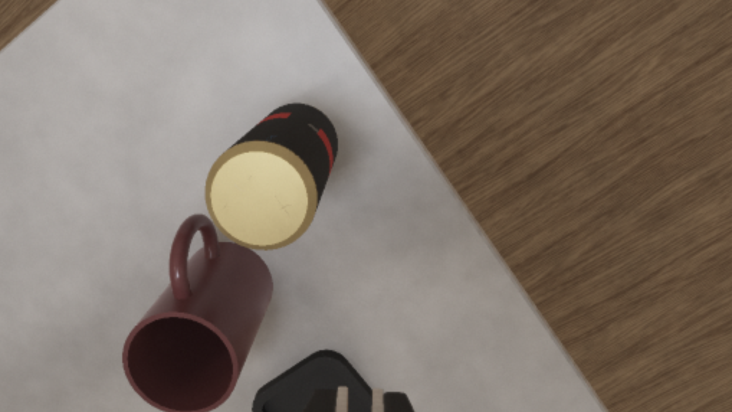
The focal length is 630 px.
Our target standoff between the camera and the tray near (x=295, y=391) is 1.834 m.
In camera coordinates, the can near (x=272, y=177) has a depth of 0.286 m.
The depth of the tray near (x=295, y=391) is 0.47 m.
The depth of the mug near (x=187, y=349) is 0.41 m.
